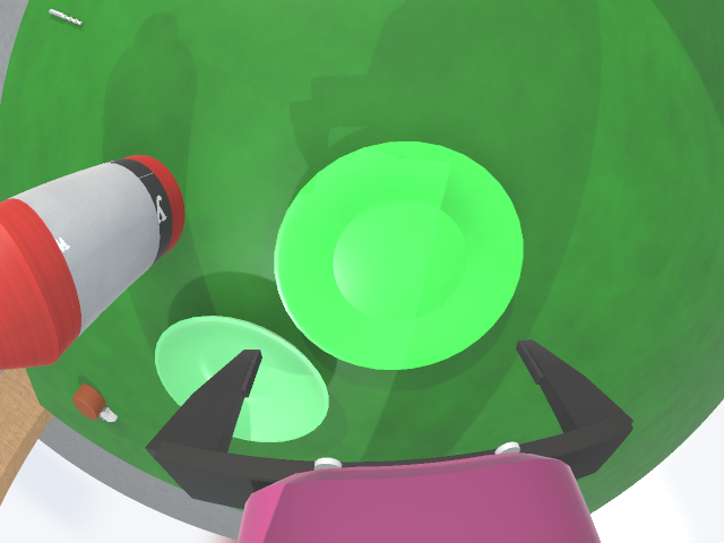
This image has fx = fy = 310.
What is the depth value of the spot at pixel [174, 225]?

Roughly 15.5 cm.

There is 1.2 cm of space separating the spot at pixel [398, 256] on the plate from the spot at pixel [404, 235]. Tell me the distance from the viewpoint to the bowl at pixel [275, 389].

The camera is 21.5 cm from the bowl at pixel [275, 389].

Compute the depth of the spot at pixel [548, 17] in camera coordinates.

10.8 cm.

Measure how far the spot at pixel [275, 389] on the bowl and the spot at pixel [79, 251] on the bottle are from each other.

It comes to 17 cm.

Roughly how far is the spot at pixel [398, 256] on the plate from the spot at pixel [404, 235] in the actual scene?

1.2 cm, going by the figure you gave.

